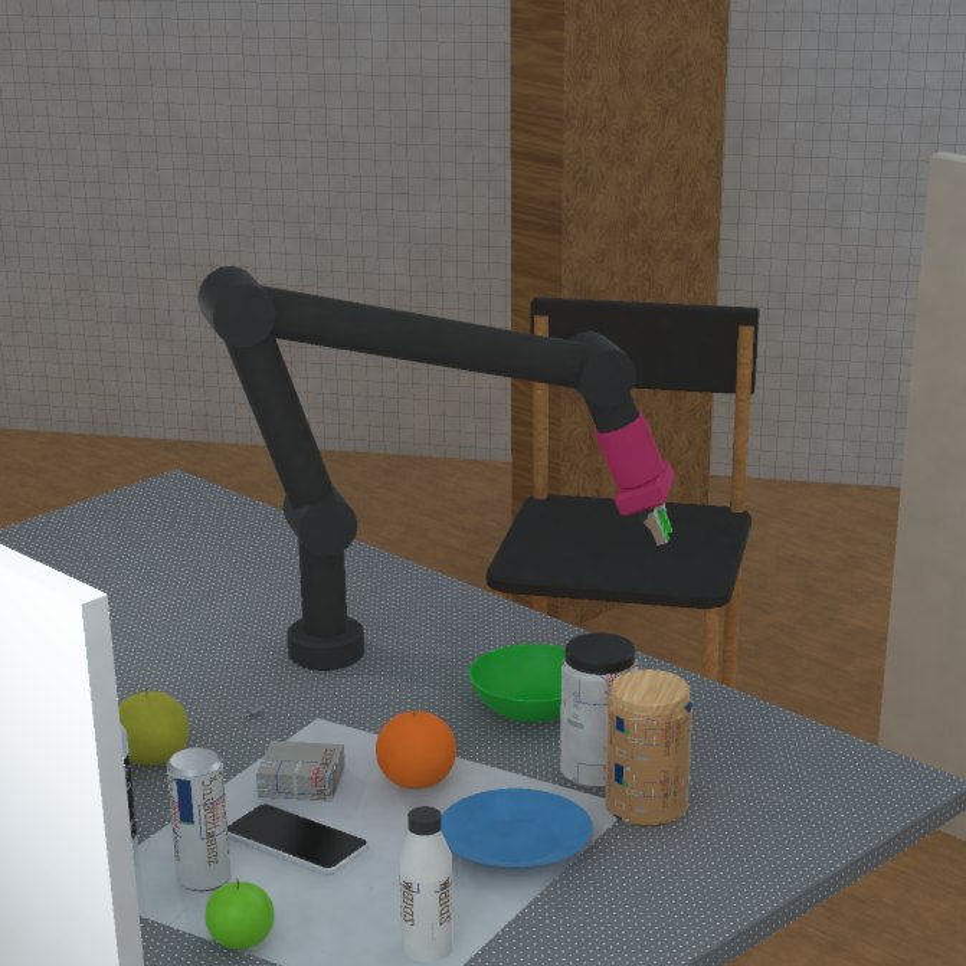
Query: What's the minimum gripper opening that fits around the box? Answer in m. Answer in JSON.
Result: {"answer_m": 0.09}
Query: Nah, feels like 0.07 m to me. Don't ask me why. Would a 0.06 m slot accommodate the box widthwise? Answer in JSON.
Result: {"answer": false}
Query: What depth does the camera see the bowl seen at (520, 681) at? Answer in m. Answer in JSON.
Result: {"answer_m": 2.45}
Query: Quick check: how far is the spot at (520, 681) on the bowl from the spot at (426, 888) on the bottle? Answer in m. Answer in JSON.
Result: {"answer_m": 0.56}
